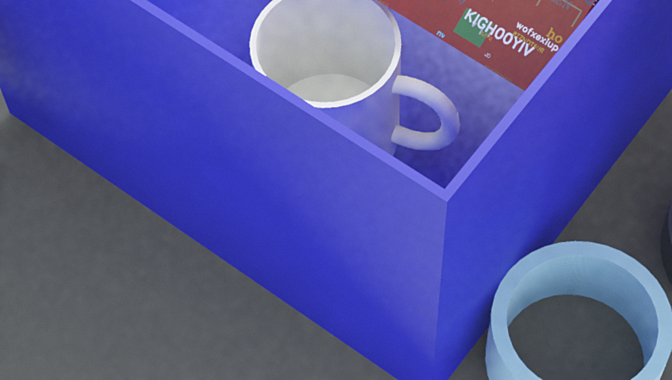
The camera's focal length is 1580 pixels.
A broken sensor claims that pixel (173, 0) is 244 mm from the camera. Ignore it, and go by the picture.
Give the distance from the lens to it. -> about 951 mm
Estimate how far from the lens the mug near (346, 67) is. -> about 910 mm
